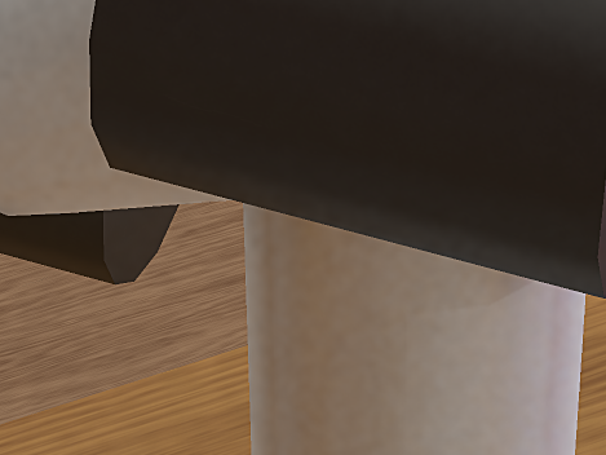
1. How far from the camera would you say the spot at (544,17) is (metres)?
0.597 m
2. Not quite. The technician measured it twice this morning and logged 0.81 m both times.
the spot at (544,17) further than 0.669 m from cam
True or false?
true
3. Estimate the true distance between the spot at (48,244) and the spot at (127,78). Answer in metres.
0.584 m
